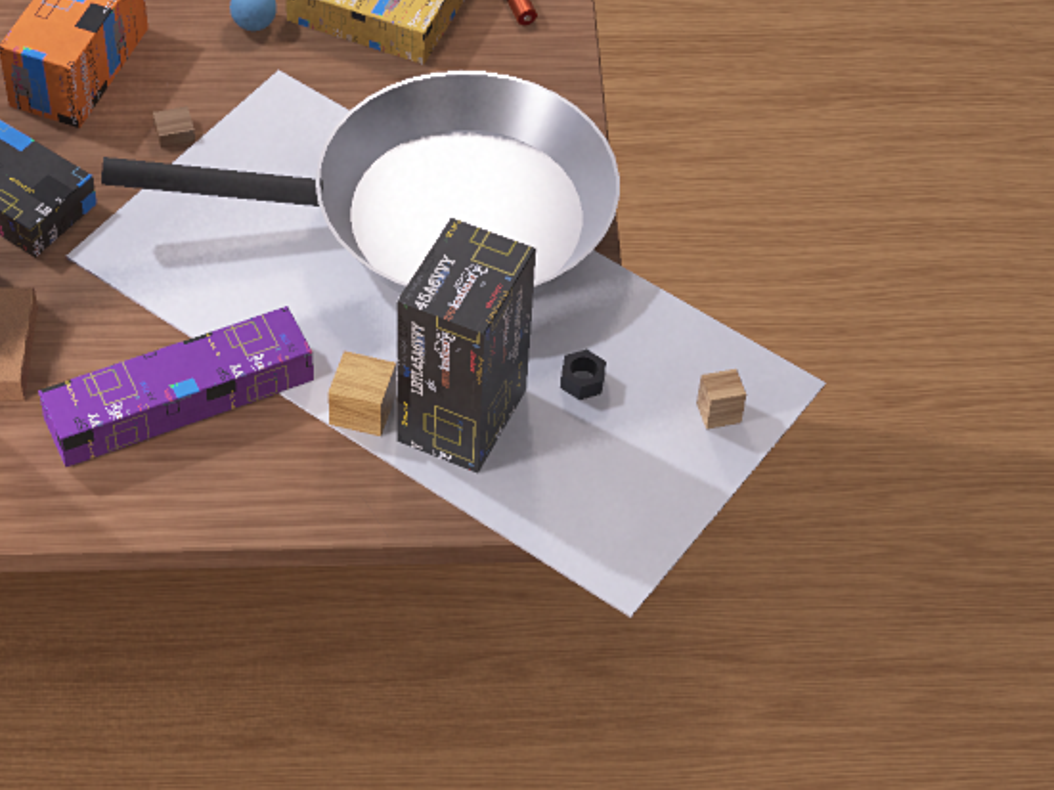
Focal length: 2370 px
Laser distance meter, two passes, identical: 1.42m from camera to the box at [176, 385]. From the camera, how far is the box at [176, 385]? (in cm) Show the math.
Depth = 142.0 cm (given)
Answer: 142.0 cm
